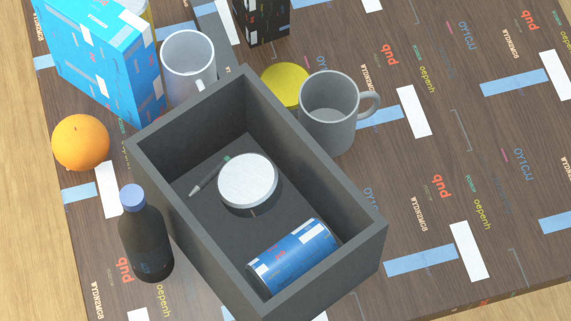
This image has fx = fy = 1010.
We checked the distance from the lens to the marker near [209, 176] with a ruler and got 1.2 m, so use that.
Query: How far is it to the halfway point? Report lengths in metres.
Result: 0.6 m
